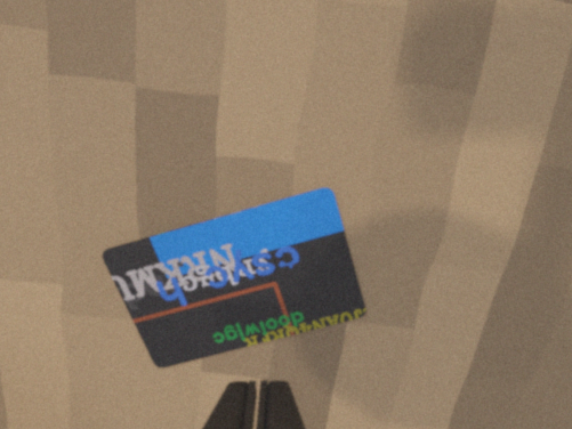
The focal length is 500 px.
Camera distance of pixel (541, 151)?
I'd say 166 mm.

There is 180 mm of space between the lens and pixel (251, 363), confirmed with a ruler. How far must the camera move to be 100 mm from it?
That comes to 80 mm.

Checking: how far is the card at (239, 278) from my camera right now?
That's 167 mm.

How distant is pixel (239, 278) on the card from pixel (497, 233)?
It comes to 86 mm.

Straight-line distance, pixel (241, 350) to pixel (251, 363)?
7 mm

